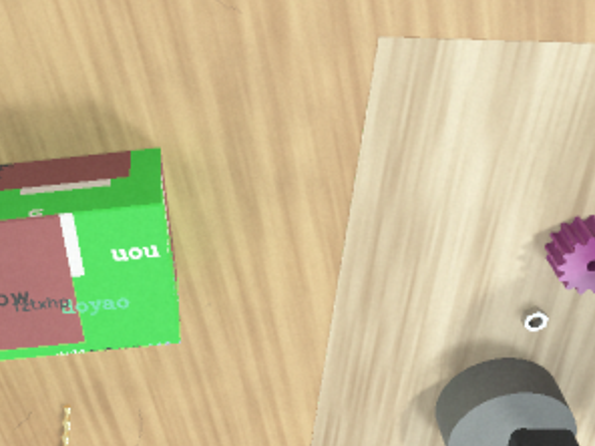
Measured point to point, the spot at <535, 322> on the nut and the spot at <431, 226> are 3 inches apart.
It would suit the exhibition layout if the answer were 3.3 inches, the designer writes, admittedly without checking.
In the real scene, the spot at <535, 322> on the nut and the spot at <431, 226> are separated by 3 inches, point to point.
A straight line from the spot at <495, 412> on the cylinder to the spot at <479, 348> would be 1.2 inches long.
